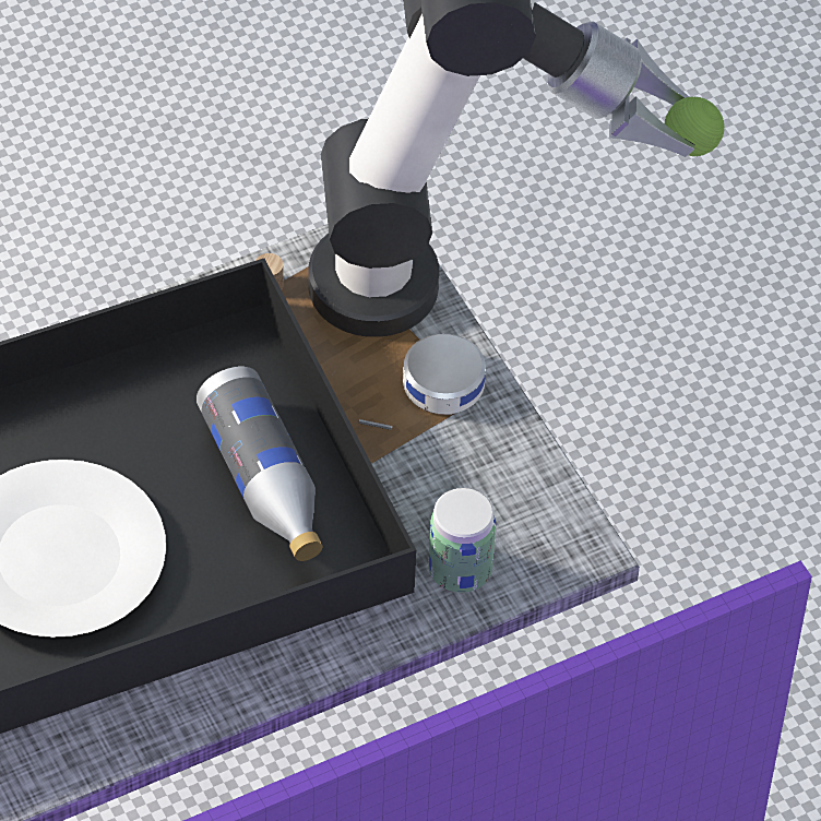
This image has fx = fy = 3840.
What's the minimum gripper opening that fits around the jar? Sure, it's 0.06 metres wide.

0.06 metres

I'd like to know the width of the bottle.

0.07 metres

